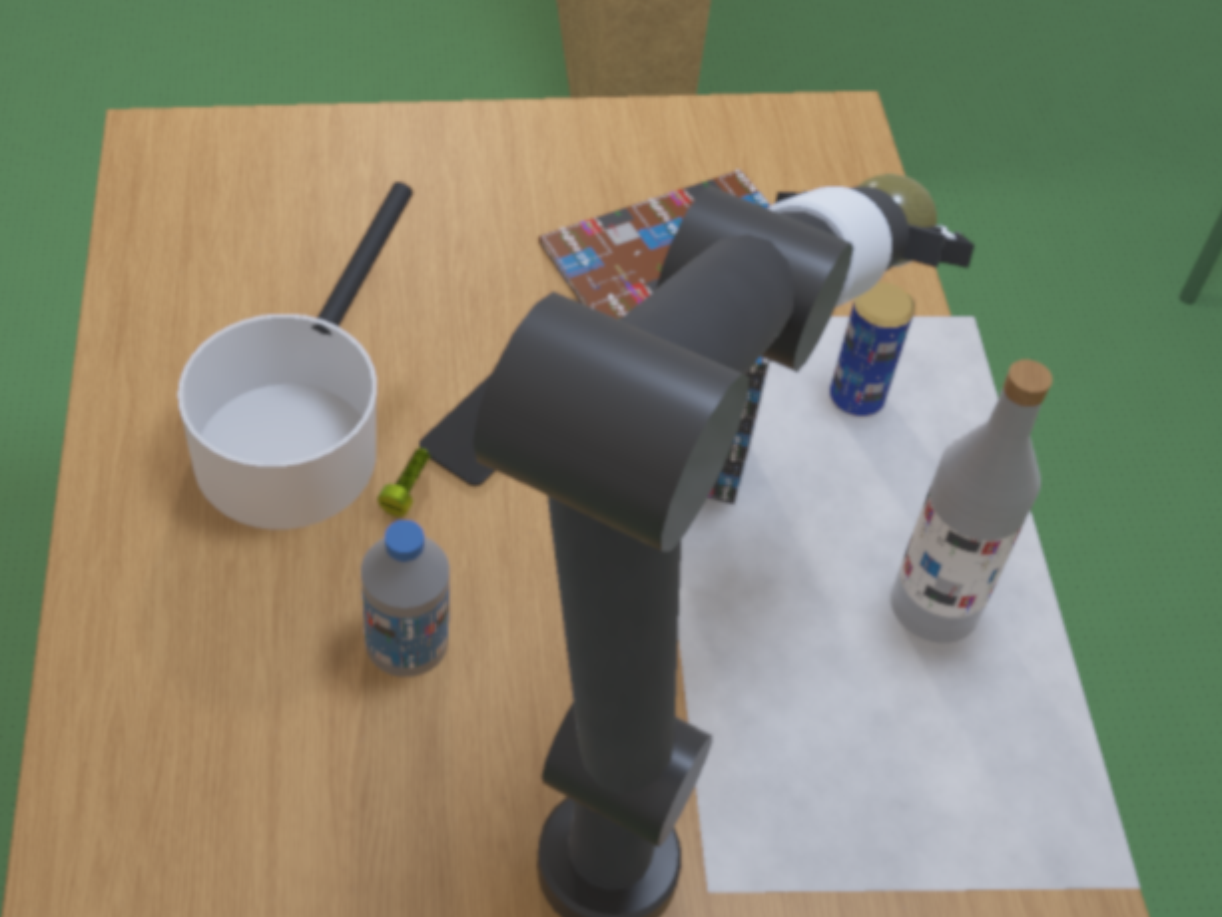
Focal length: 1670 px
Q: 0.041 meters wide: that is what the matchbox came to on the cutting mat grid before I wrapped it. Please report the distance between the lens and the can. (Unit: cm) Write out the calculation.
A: True size ~ 5.2 cm
Endpoints: (843, 341), (900, 358)
Size in pixels = sqrt((900 - 843)**2 + (358 - 341)**2) = 59 px
Depth = focal length * true size / size in pixels = 1670 * 5.2 / 59 = 147.2 cm
